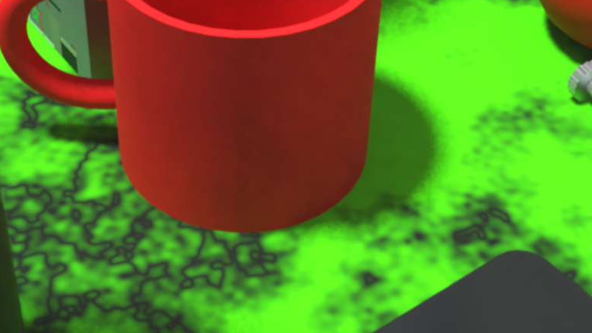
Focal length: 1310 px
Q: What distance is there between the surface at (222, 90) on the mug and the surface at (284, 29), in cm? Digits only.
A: 2.6
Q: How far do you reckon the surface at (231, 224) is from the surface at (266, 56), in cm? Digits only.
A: 6.7
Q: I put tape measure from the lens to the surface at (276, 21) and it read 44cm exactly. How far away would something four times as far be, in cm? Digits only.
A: 176
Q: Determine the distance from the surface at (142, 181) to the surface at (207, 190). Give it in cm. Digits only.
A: 2.7
